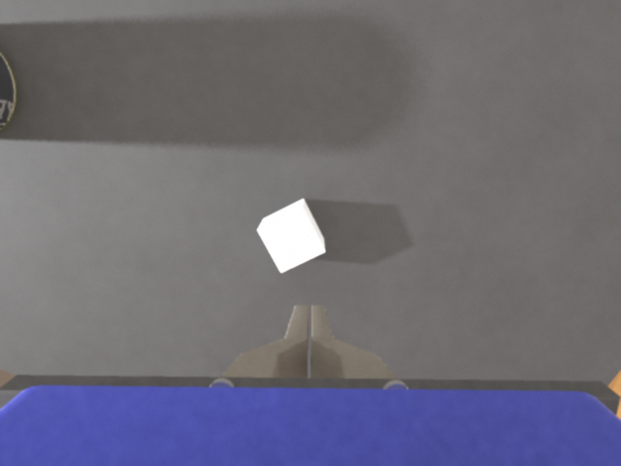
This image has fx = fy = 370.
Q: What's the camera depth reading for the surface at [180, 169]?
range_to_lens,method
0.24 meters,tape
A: 0.24 meters.
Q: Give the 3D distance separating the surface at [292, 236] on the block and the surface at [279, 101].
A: 0.084 meters.
